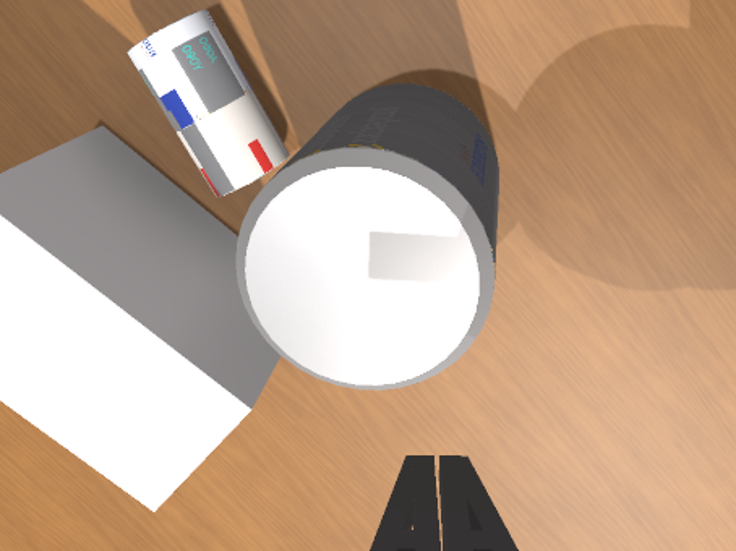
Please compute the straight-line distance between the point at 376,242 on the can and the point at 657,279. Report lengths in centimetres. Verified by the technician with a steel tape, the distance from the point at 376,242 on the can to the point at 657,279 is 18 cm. 18 cm
